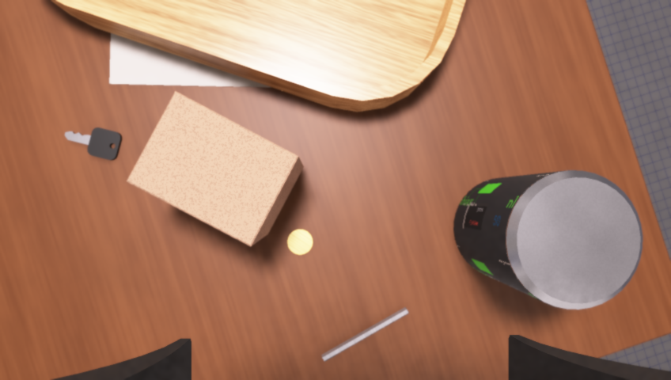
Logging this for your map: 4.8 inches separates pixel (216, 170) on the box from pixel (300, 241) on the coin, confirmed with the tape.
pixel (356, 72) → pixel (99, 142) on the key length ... 8.4 inches.
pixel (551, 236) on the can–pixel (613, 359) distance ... 42.8 inches.
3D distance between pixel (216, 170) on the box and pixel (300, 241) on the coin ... 4.8 inches.
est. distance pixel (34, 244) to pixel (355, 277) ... 10.2 inches.
